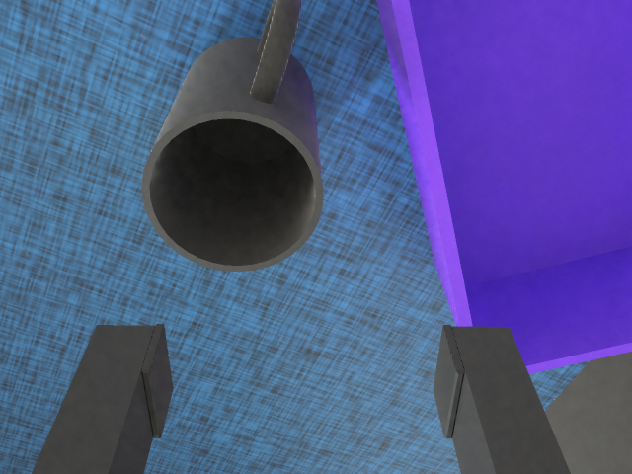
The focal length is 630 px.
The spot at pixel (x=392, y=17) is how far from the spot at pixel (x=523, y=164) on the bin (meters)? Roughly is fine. 0.14
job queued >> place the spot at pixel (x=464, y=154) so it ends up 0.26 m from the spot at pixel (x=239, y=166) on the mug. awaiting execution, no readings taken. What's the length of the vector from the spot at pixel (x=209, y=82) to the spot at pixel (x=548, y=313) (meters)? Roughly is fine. 0.22
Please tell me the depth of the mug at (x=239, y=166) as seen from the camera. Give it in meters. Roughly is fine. 0.34
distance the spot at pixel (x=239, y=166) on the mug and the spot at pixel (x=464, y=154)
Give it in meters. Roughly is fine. 0.12
